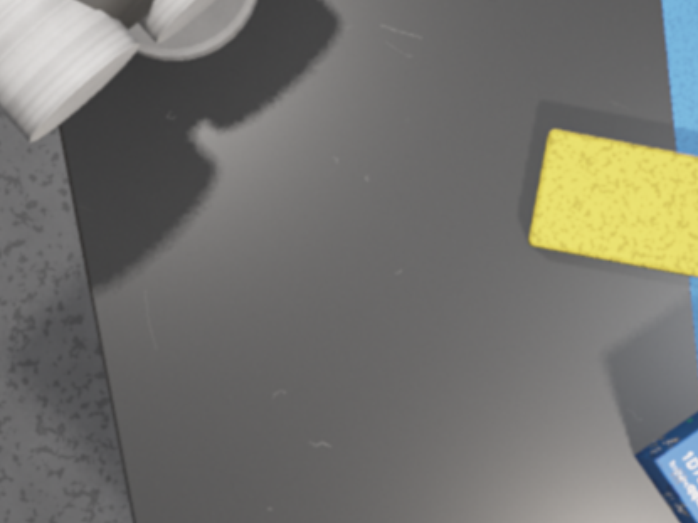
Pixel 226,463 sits 2.2m from the camera.
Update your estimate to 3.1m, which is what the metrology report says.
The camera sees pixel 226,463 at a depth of 3.1m.
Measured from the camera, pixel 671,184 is 3.1m away.
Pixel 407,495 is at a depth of 3.1m.
